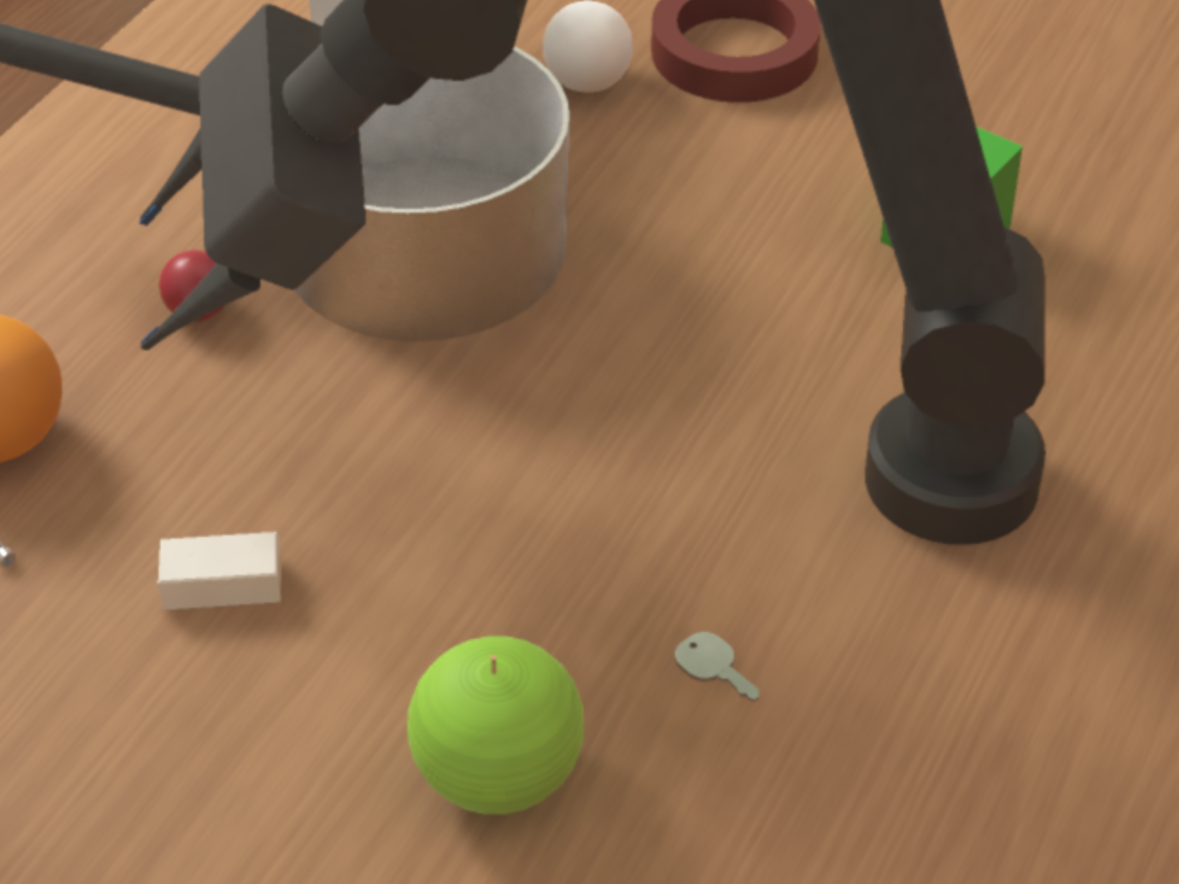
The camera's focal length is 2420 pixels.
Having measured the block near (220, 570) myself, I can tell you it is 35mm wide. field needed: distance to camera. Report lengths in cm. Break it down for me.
Real size ≈ 3.5 cm (your figure)
Endpoints: (217, 536), (222, 604)
Size in pixels = √((222 - 217)² + (604 - 536)²) = 68 px
Distance = focal length × real size / size in pixels = 2420 × 3.5 / 68 = 124.6 cm
